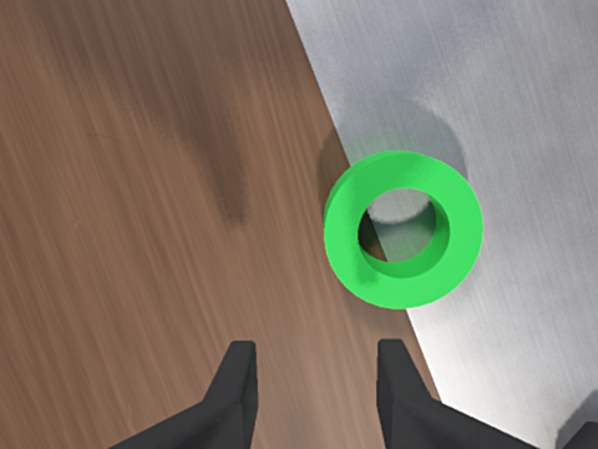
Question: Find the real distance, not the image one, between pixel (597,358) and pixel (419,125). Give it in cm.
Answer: 12.2cm

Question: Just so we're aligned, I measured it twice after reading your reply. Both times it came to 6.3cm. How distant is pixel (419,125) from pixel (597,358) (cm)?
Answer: 6.3cm

